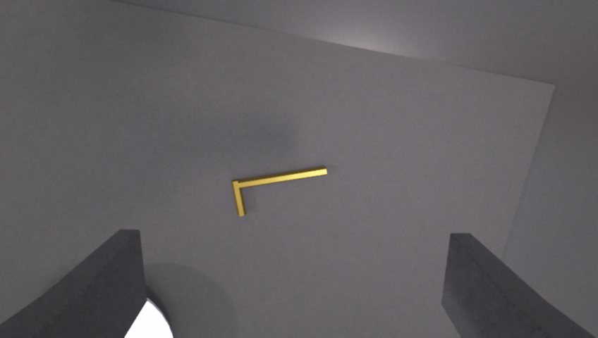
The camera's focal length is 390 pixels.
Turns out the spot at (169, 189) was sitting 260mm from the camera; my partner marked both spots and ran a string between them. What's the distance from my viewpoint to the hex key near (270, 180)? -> Roughly 257mm.
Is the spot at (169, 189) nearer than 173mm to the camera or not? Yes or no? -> No.
